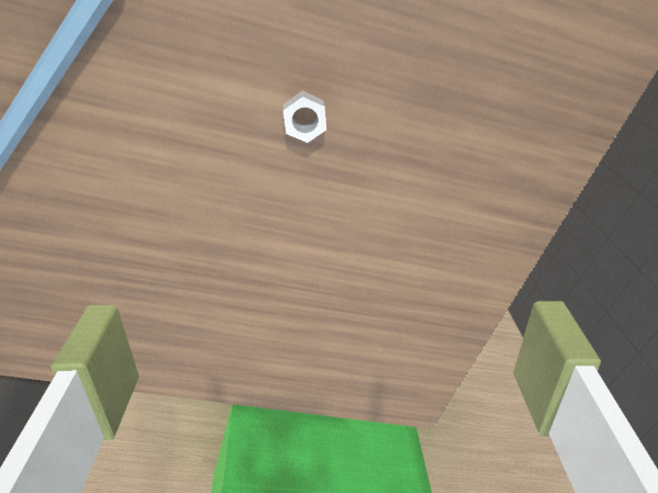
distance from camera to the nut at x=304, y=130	233 mm
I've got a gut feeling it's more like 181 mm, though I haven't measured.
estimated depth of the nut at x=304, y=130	233 mm
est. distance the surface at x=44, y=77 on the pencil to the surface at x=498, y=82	206 mm
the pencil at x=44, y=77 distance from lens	208 mm
